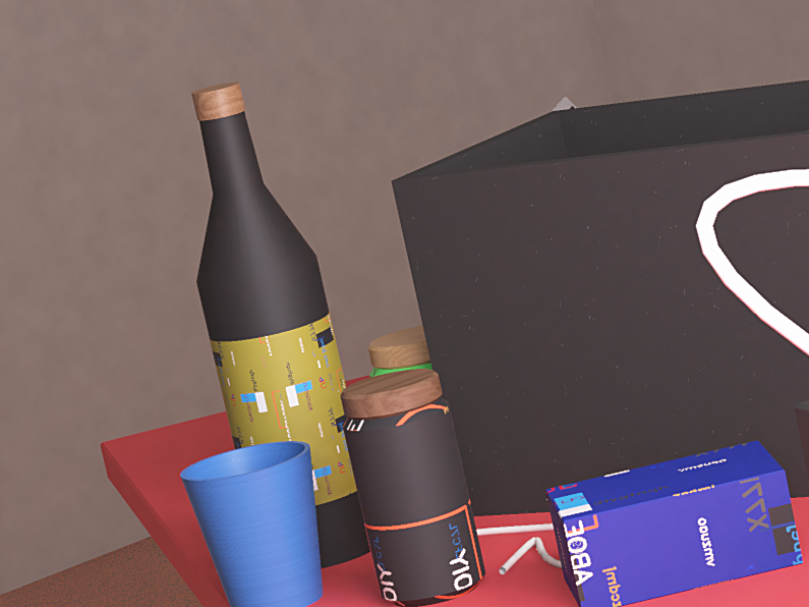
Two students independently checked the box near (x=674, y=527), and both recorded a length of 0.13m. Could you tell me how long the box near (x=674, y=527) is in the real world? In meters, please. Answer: 0.13
